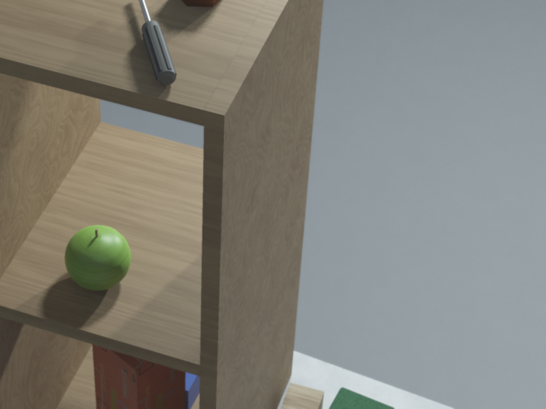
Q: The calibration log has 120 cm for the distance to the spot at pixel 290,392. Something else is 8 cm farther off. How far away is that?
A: That comes to 128 cm.
